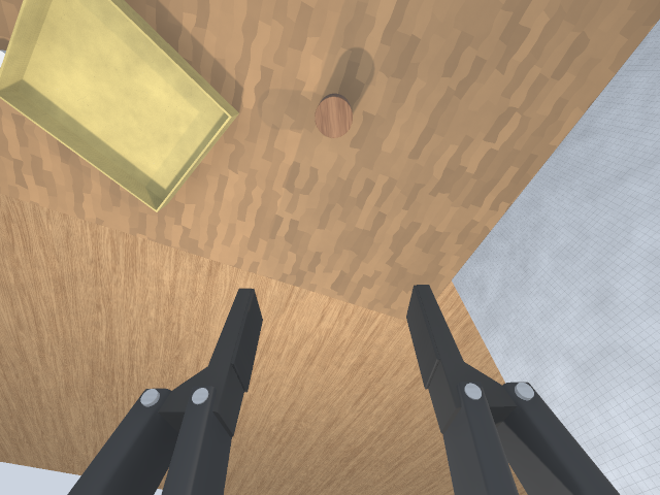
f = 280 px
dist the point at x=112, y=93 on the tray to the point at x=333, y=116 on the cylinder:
31 cm
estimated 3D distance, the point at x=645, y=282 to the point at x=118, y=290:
211 cm
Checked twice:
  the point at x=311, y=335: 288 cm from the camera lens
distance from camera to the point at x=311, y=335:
288 cm
